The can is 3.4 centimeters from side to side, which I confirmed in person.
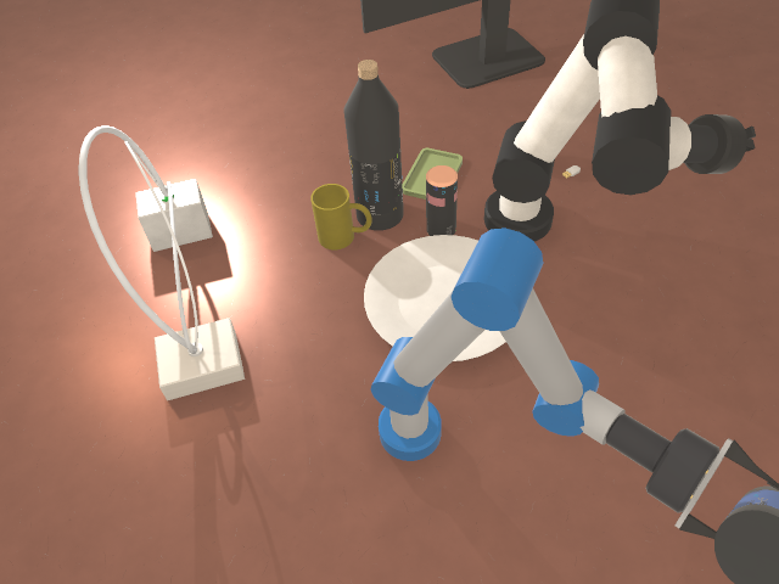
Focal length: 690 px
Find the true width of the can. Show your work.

Physical size: about 3.4 cm (given)
Answer: 3.4 cm
